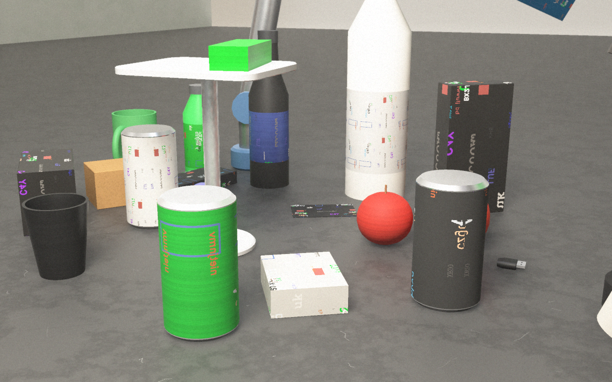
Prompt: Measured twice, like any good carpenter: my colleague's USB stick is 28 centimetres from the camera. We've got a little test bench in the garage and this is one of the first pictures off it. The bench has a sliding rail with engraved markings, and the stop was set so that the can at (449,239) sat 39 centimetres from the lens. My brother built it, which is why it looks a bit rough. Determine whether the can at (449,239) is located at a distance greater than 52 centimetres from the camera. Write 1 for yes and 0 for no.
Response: 0

